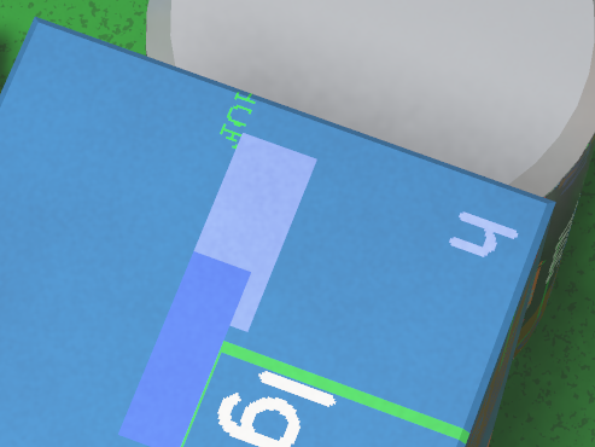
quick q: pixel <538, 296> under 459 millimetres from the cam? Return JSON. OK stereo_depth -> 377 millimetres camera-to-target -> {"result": true}
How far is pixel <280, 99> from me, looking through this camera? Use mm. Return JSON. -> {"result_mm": 325}
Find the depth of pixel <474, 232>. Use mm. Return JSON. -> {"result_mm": 224}
